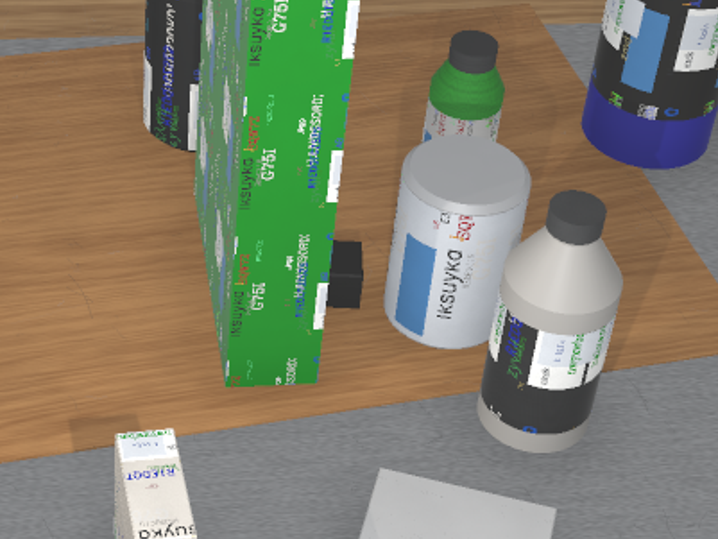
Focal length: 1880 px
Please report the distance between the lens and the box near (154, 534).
89.5 centimeters
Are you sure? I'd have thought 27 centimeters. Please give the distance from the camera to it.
89.5 centimeters
